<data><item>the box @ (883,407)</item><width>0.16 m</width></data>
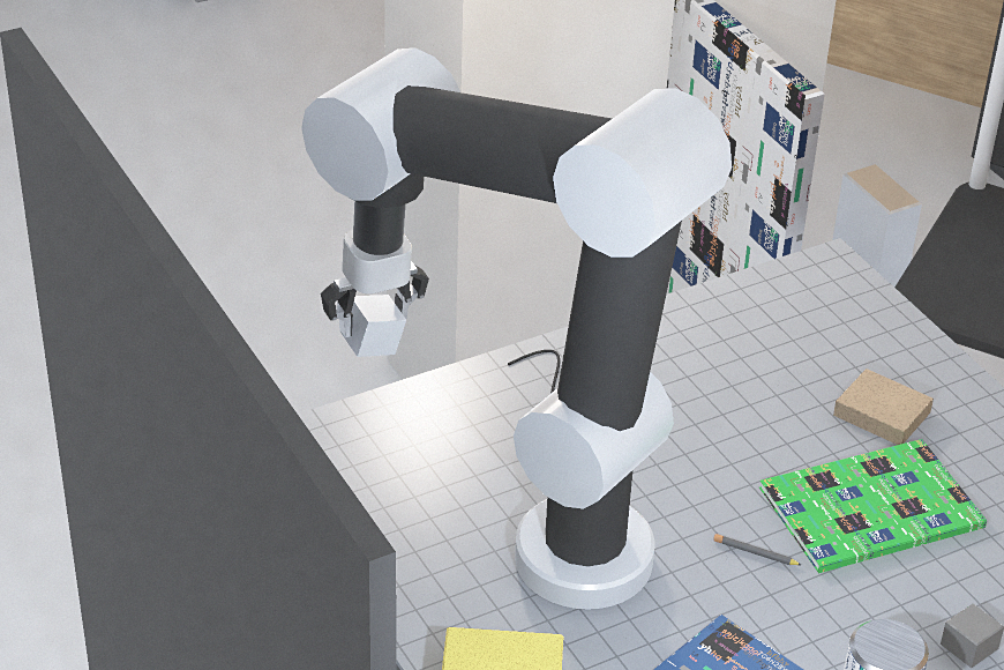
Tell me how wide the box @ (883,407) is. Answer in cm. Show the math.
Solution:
Physical size ≈ 16.0 cm (as stated)
No estimate is needed, so the answer is 16.0 cm.
